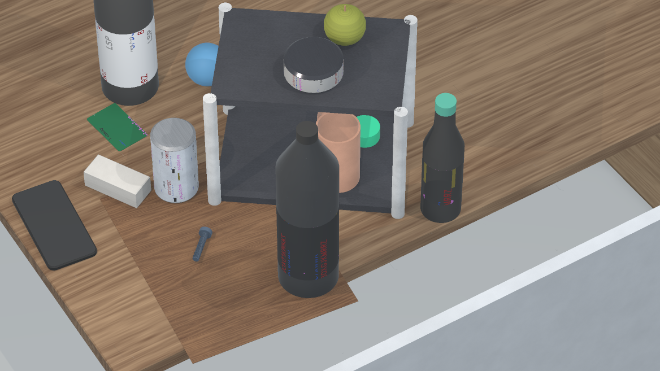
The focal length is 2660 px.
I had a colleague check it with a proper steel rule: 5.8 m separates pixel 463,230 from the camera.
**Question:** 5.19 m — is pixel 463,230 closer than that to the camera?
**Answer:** No.

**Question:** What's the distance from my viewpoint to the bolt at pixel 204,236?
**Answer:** 4.54 m.

